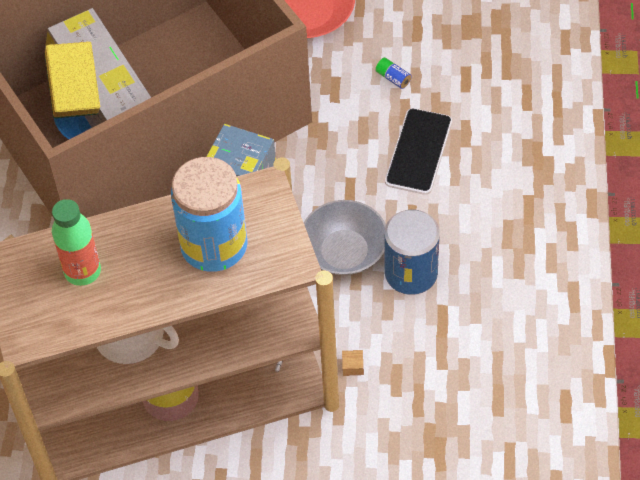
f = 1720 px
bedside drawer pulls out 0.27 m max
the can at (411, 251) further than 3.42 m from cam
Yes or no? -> no
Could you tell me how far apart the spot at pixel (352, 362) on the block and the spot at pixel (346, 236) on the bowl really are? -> 0.21 m
